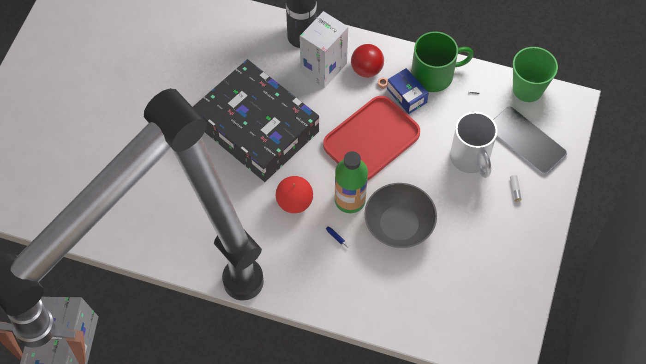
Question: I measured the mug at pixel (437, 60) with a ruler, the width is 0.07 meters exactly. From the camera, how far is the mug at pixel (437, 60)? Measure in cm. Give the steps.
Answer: Real span = 7.0 cm, as given
Edge pixels: (416, 42), (453, 73)
Apparent span = √((453 − 416)² + (73 − 42)²) = 48 px
Focal length ≈ 1070 px
Depth = focal length × real span ÷ apparent span = 1070 × 7.0 ÷ 48 = 156.0 cm
